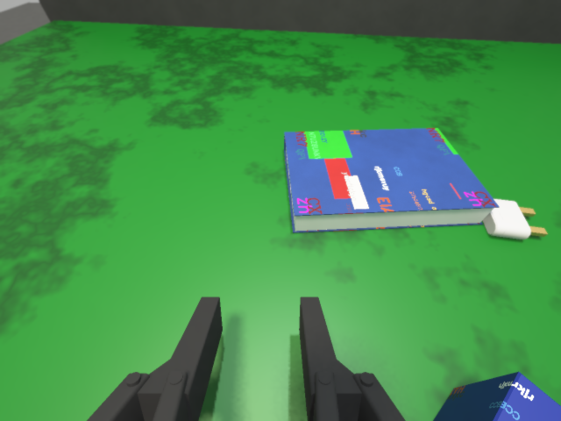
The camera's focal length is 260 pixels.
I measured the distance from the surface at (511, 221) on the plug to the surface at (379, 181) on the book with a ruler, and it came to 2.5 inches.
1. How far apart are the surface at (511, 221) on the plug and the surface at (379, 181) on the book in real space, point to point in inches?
2.5 inches
